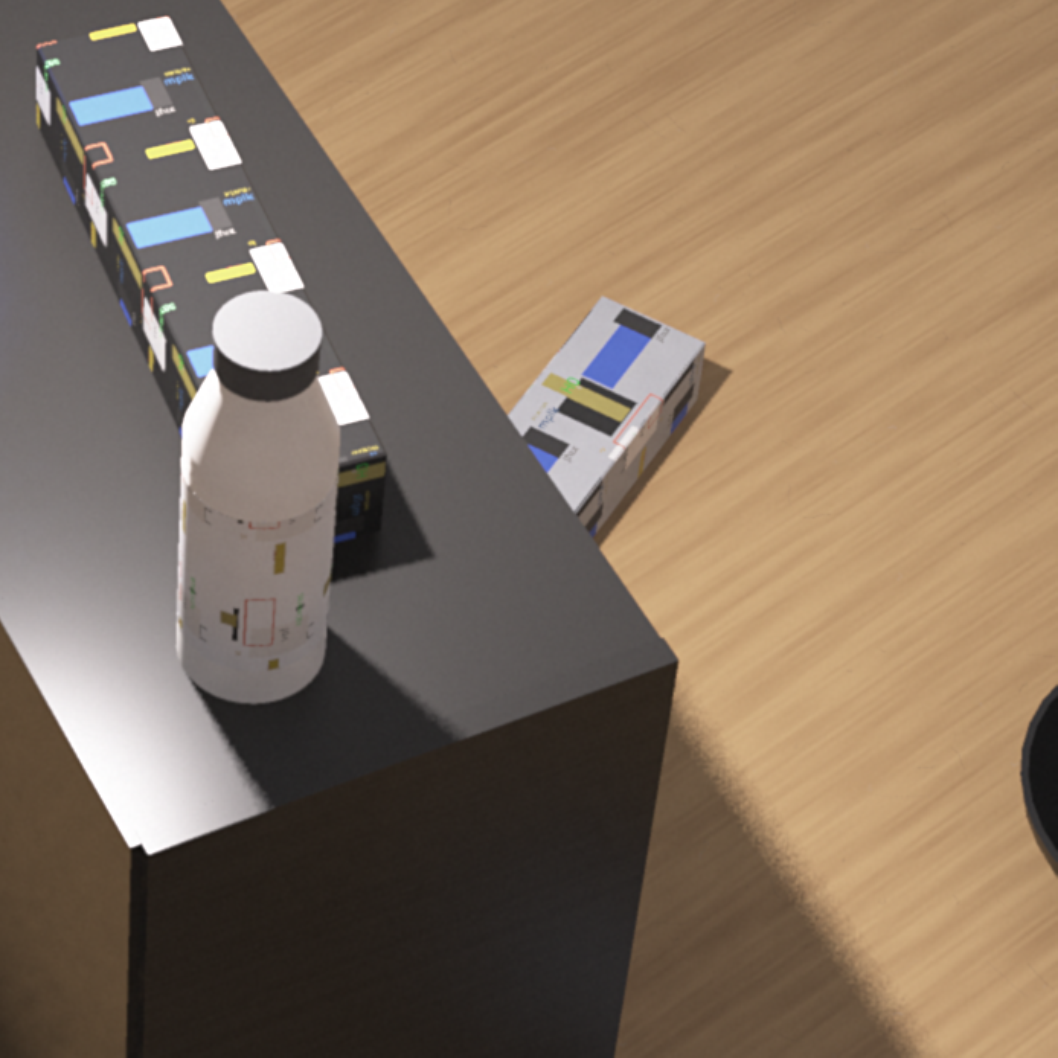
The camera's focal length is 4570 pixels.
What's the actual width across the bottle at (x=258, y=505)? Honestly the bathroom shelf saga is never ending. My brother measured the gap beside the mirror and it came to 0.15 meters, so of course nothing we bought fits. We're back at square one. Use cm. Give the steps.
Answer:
Distance ≈ 129.3 cm
Endpoints: (182, 493), (334, 500)
Span in the image = sqrt((334 - 182)^2 + (500 - 493)^2) = 152 px
Actual span = distance * span in the image / focal length = 129.3 * 152 / 4570 = 4.3 cm
